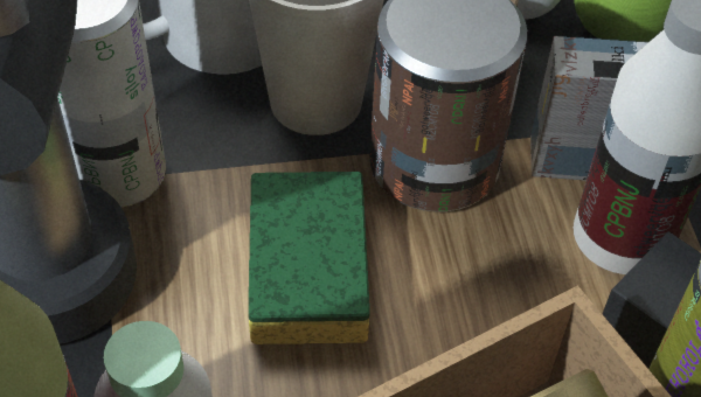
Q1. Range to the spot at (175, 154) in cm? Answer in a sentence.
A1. It's about 65.1 centimeters away.

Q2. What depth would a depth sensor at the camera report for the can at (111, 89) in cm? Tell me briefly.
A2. Estimated at 55.2 centimeters.

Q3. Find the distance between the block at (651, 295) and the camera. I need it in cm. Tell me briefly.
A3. About 54.7 centimeters from the camera.

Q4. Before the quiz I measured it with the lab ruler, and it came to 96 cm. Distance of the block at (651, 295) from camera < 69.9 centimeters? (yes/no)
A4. no

